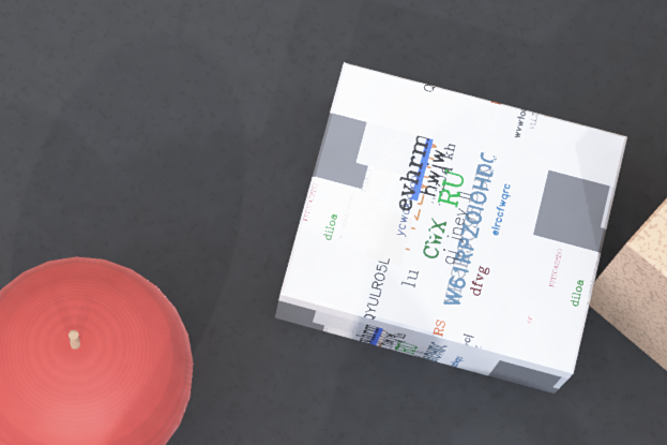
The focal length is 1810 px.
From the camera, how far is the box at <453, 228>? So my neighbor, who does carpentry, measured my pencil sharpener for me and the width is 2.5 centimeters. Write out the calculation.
Real size ≈ 8.3 cm
Endpoints: (309, 191), (597, 266)
Size in the image = √((597 − 309)² + (266 − 191)²) = 298 px
Distance = focal length × real size ÷ size in the image = 1810 × 8.3 ÷ 298 = 50.4 cm
